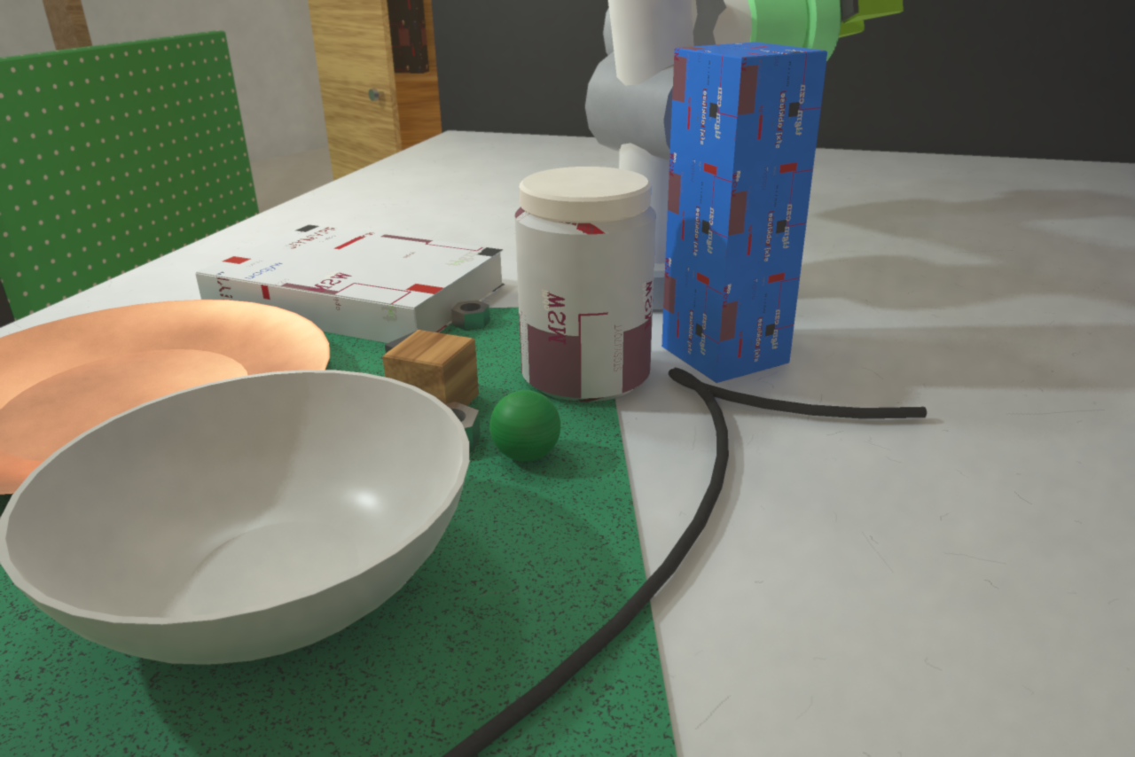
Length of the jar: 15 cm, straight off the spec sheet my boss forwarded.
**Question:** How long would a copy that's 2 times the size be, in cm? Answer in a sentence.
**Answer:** That would be 30 cm.

